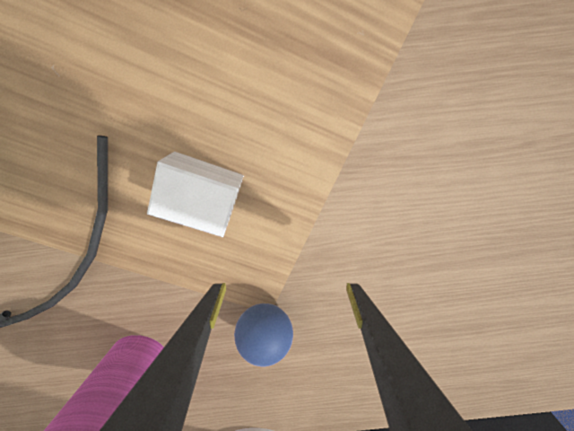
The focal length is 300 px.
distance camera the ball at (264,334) Approx. 7.7 inches.
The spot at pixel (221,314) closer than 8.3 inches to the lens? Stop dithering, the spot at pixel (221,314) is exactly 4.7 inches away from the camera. Yes.
